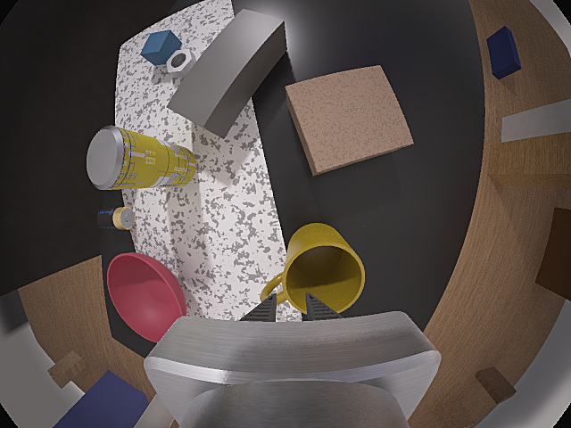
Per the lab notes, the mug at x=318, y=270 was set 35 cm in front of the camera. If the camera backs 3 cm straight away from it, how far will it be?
38 cm

